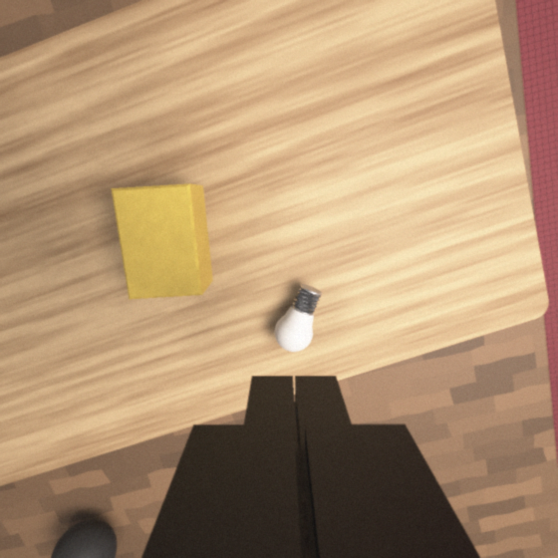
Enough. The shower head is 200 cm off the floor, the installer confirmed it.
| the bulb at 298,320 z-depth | 20.3 cm |
